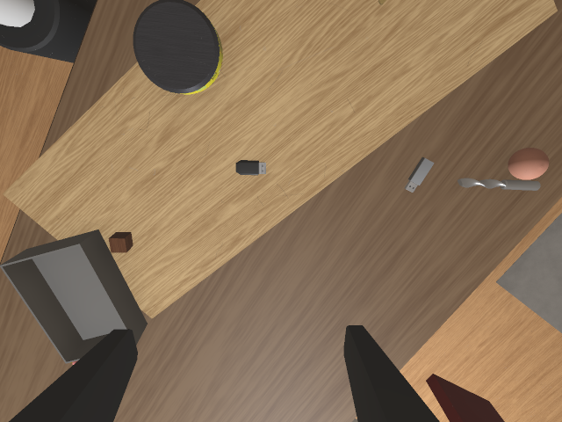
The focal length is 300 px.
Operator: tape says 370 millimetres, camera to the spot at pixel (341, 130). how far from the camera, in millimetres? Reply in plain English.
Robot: No need to estimate: it's 370 millimetres.
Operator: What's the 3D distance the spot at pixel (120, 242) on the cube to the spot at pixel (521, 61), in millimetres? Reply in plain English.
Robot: 534 millimetres
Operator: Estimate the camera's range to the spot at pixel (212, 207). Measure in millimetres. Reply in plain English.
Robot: 394 millimetres from the camera.
